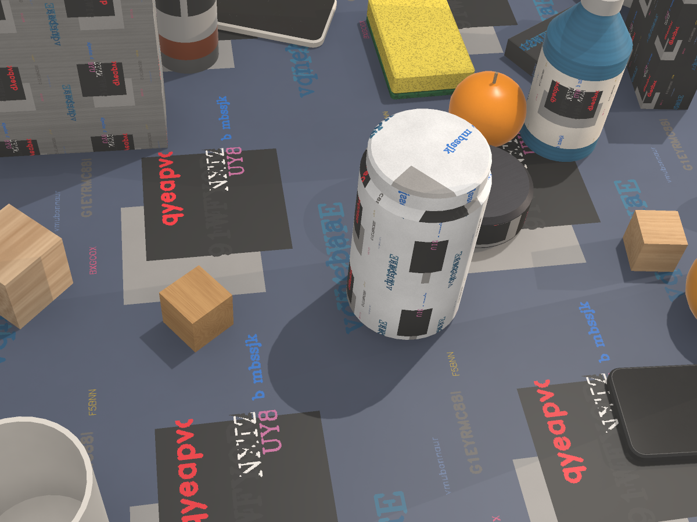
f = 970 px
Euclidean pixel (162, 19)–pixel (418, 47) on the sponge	22 cm
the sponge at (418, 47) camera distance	84 cm
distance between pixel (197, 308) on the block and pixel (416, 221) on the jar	17 cm
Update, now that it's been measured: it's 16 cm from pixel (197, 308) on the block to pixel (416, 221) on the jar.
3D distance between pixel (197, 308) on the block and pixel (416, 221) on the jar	16 cm
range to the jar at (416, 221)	56 cm
